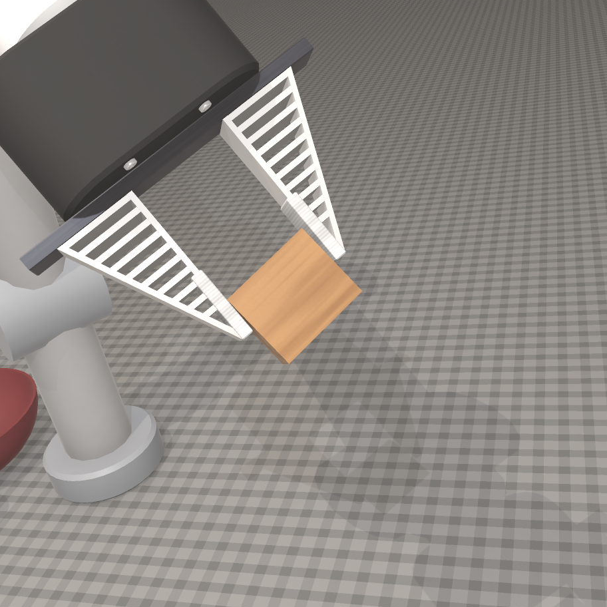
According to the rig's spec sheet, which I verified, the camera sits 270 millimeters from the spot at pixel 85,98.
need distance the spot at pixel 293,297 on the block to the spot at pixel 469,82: ~1610 millimeters
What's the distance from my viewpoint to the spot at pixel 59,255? ~292 millimeters
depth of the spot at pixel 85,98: 270 millimeters
